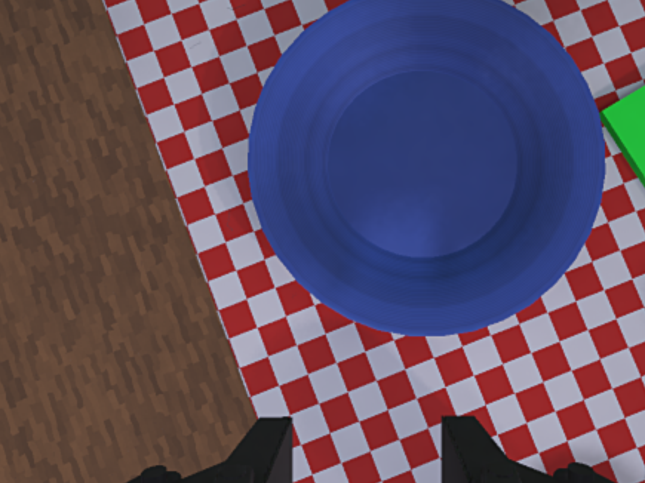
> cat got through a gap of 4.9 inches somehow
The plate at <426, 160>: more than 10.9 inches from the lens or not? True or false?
False.
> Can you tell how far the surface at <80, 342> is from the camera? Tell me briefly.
The surface at <80, 342> is at a depth of 38.1 inches.
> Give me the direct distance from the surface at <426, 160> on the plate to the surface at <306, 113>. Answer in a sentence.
The vector from the surface at <426, 160> on the plate to the surface at <306, 113> has a length of 2.6 inches.
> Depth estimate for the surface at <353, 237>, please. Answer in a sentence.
The surface at <353, 237> has a depth from the camera of 9.2 inches.
